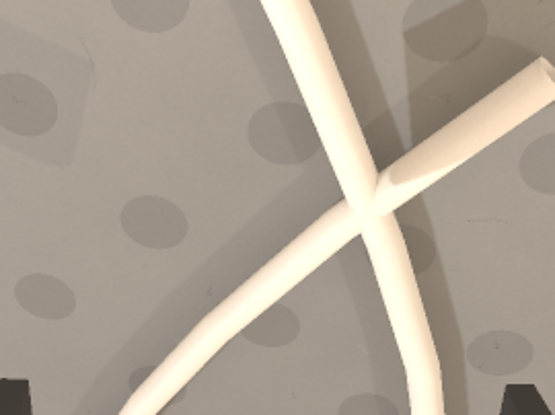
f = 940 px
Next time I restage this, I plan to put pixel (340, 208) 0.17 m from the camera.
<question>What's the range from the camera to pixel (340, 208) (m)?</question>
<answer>roughly 0.168 m</answer>
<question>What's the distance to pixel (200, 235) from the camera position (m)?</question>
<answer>roughly 0.181 m</answer>
